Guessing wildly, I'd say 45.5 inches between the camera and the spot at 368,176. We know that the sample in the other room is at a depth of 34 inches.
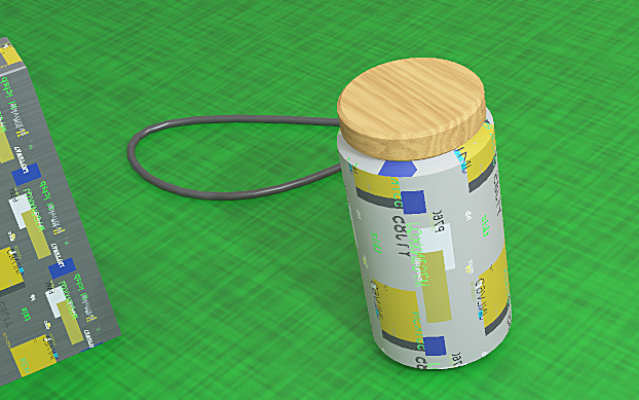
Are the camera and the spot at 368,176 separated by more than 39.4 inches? no
